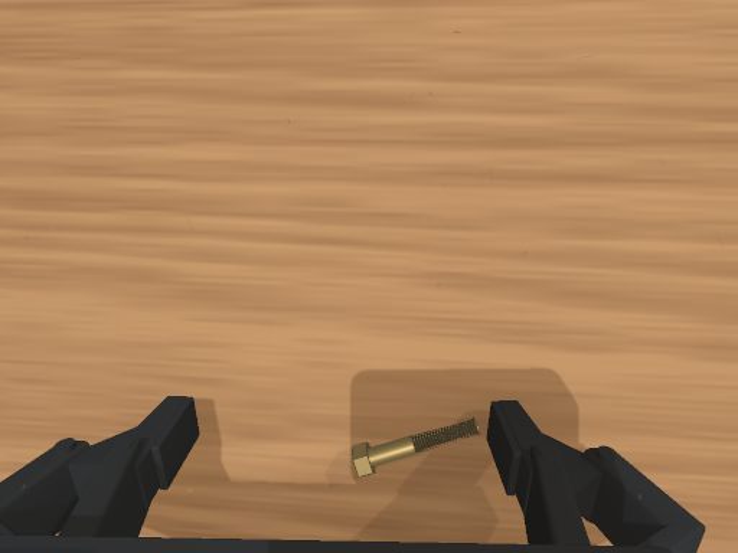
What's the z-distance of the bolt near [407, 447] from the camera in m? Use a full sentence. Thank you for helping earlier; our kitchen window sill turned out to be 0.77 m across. The range from the camera to the bolt near [407, 447] is 0.126 m.
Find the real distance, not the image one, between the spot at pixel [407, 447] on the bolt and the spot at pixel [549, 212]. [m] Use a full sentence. Going straight from the spot at pixel [407, 447] on the bolt to the spot at pixel [549, 212] covers 0.088 m.
